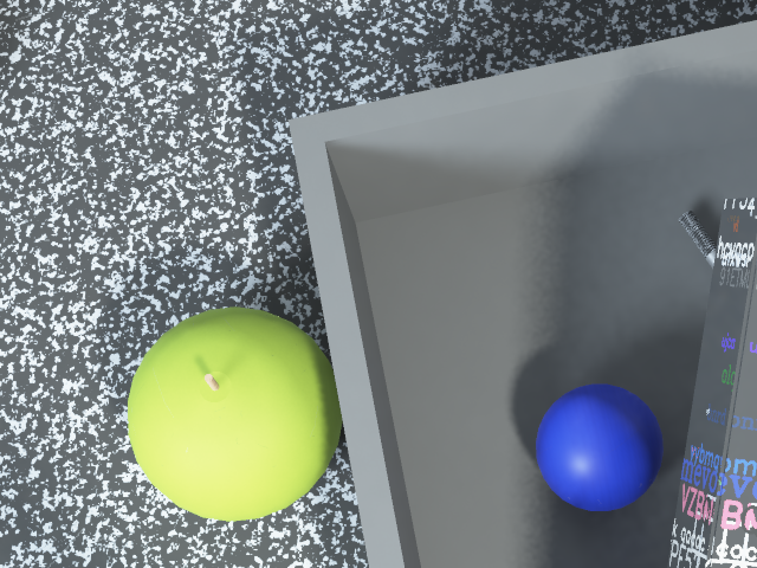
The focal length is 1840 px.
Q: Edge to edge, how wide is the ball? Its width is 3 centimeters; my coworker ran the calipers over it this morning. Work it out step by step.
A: Physical size = 3.0 cm (your figure)
No estimate is needed, so the answer is 3.0 cm.
